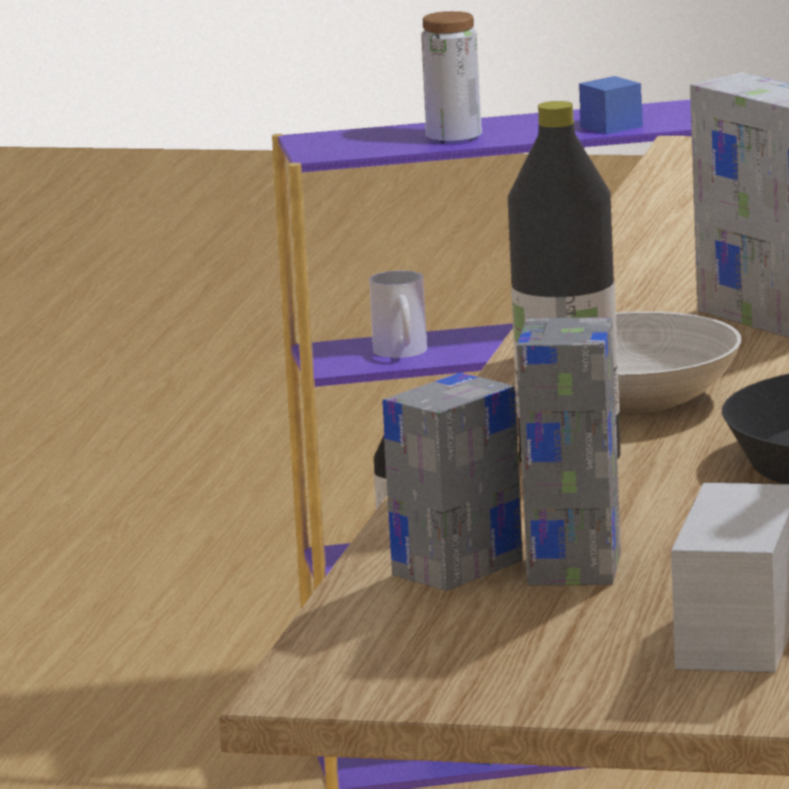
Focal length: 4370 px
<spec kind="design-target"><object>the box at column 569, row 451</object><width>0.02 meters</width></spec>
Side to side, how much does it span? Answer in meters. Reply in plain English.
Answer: Approximately 0.07 meters.
